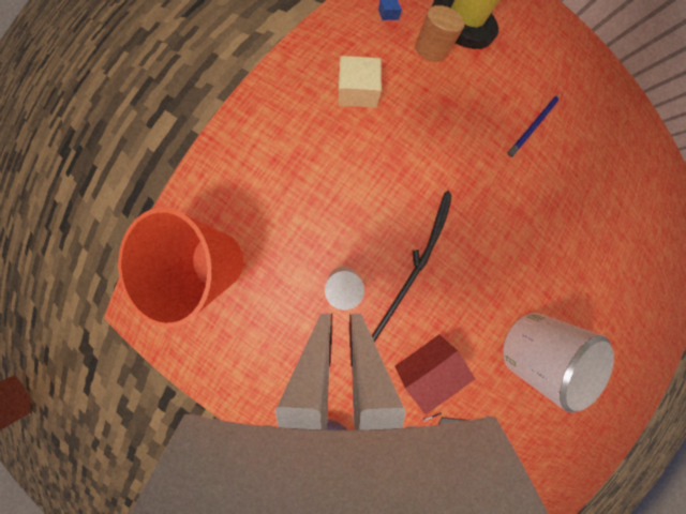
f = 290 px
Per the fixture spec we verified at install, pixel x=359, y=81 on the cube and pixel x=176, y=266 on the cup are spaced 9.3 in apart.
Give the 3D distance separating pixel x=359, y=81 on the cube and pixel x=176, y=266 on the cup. 9.3 in
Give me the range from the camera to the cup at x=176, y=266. roughly 9.3 in
